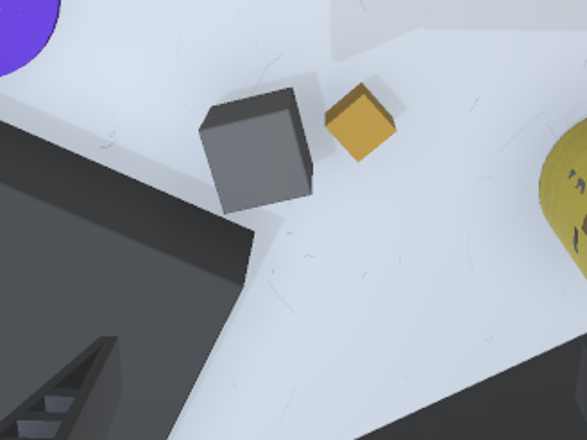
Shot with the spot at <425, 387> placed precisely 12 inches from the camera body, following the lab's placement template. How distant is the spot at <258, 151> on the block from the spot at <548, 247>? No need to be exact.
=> 5 inches
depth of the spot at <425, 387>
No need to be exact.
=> 12 inches
